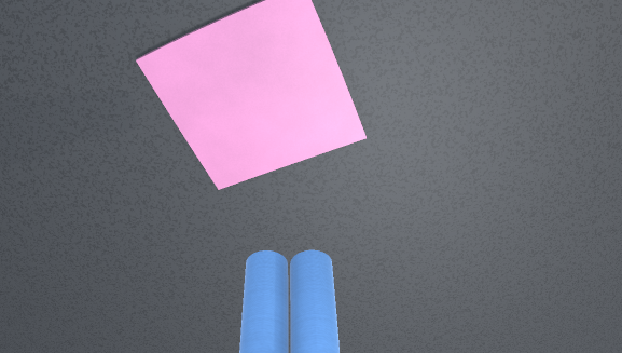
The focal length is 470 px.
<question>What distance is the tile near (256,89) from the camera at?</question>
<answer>I'd say 22.9 centimetres.</answer>
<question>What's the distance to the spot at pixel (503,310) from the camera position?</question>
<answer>I'd say 36.4 centimetres.</answer>
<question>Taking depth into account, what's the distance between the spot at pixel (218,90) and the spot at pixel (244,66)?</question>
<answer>That's roughly 1.9 centimetres.</answer>
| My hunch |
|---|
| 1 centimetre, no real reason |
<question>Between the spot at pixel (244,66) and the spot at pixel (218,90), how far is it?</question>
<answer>That's roughly 1.9 centimetres.</answer>
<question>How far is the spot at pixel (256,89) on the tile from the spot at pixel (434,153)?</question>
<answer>Straight line: 10.8 centimetres.</answer>
